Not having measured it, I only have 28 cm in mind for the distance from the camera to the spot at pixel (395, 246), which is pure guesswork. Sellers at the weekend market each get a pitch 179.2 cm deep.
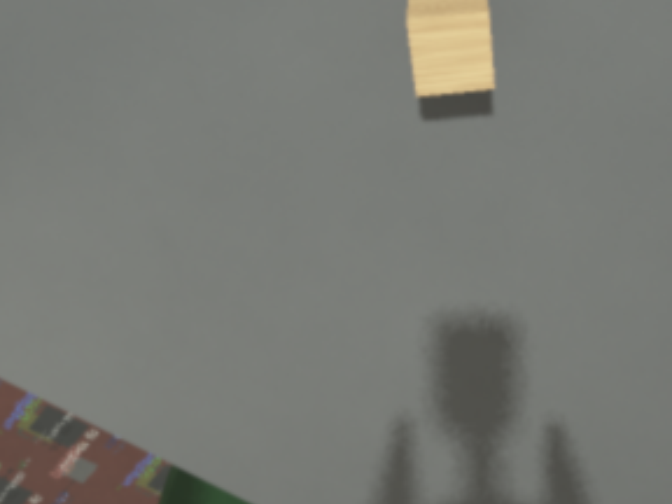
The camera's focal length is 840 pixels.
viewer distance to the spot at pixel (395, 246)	33.1 cm
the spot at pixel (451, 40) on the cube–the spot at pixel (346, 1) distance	4.3 cm
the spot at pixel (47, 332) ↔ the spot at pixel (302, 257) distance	12 cm
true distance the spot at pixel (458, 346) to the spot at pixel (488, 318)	2 cm
